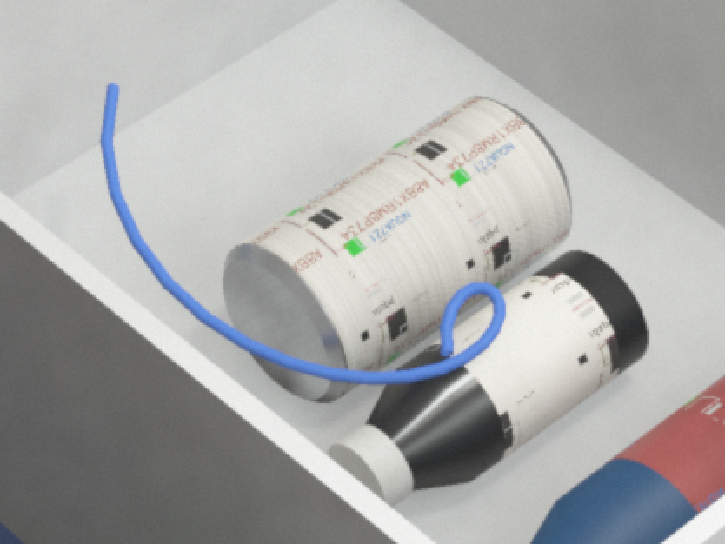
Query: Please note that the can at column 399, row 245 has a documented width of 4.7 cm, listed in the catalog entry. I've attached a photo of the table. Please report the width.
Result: Edge to edge, the can at column 399, row 245 spans 4.7 cm.
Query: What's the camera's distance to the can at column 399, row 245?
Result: The camera is separated from the can at column 399, row 245 by 86.7 cm.
